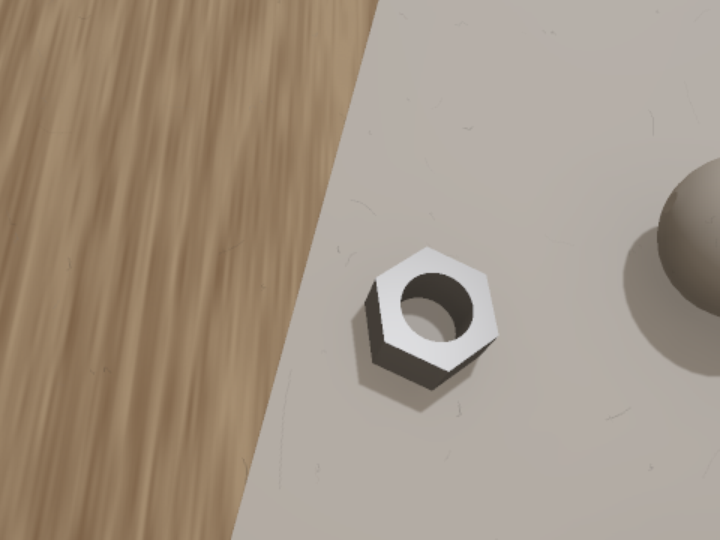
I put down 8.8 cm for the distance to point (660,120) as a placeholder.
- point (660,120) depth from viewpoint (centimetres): 27.3
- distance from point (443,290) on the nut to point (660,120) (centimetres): 12.2
